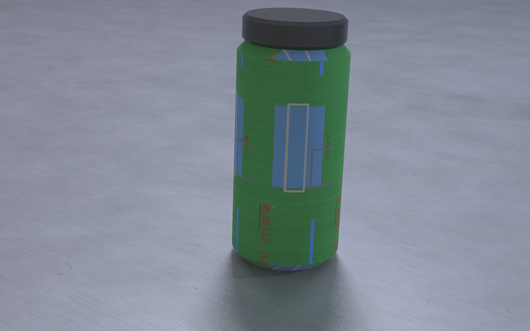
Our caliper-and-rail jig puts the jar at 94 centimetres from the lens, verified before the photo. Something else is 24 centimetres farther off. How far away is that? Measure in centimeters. 118 centimetres.
